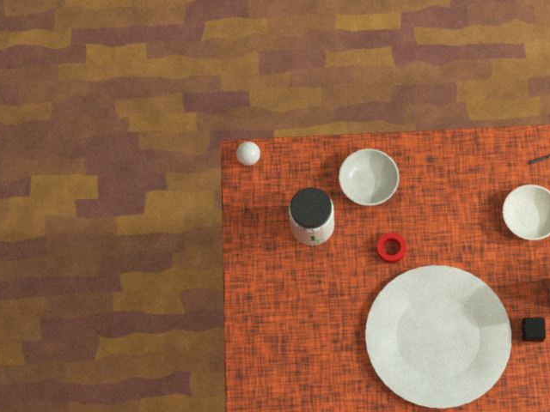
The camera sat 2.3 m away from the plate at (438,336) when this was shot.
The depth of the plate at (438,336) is 2.3 m.
